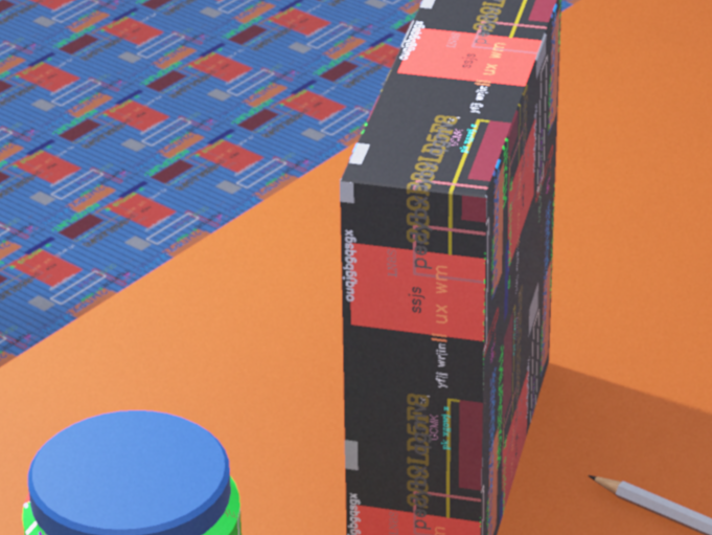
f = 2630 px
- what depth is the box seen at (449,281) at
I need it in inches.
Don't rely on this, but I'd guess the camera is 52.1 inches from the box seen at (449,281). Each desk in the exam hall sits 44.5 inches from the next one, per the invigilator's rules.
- 42.6 inches
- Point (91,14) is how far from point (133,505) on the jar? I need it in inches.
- 96.7 inches
